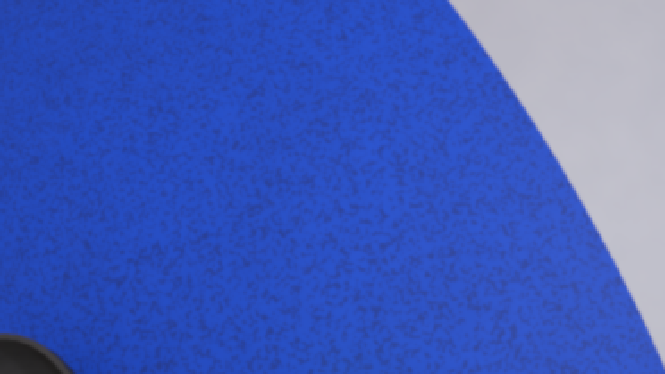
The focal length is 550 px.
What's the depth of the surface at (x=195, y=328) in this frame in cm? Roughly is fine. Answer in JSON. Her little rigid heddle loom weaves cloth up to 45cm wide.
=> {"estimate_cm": 25}
